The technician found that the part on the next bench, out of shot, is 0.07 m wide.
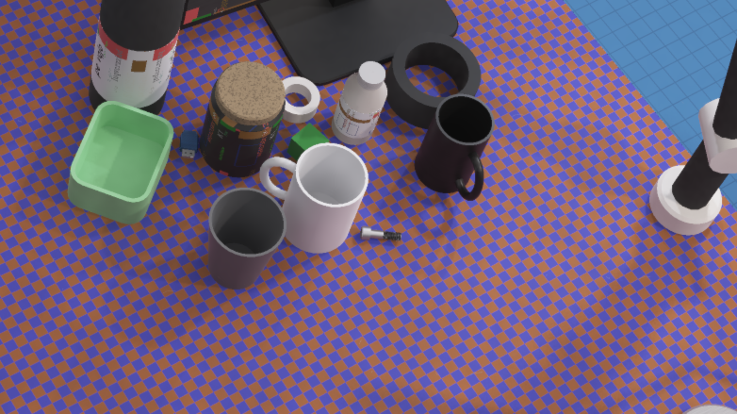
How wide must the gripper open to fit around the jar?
Maybe 0.08 m.

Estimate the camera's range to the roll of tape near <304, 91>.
The roll of tape near <304, 91> sits about 2.17 m away.

